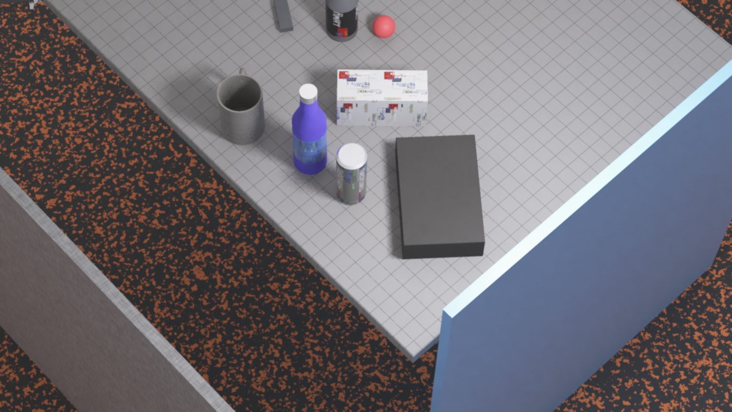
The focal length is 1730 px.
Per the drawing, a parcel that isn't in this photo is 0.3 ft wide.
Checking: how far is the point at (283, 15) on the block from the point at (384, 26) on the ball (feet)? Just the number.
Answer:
0.6
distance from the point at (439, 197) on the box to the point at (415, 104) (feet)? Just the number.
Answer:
0.6
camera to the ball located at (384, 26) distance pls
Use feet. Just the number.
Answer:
10.4
